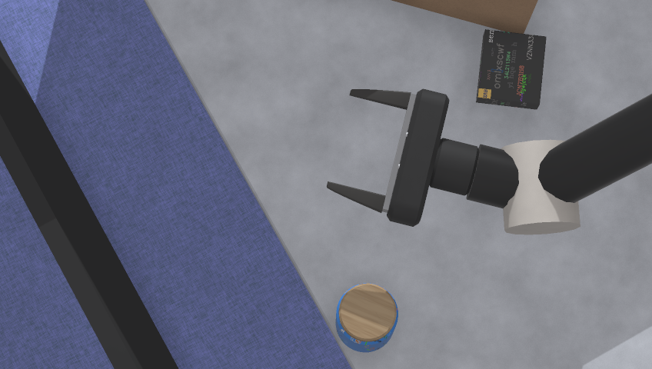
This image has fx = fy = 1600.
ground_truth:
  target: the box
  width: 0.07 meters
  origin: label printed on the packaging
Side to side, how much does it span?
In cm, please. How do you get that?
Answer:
Real size: about 7.0 cm, as given
No estimate is needed, so the answer is 7.0 cm.
